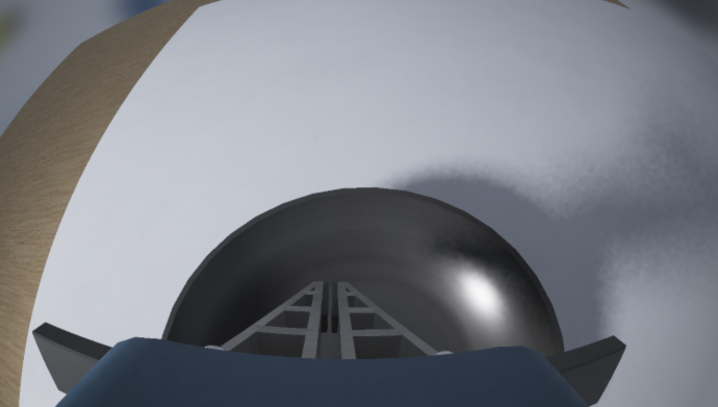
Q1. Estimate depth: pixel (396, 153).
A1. In camera coordinates, pixel (396, 153) has a depth of 0.192 meters.

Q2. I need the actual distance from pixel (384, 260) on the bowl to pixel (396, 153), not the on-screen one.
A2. The segment joining pixel (384, 260) on the bowl and pixel (396, 153) has a length of 0.079 meters.

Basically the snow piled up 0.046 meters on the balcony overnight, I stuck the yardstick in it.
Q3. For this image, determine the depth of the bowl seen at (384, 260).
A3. Measured from the camera, the bowl seen at (384, 260) is 0.14 meters away.

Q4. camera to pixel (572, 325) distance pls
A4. In camera coordinates, pixel (572, 325) has a depth of 0.124 meters.

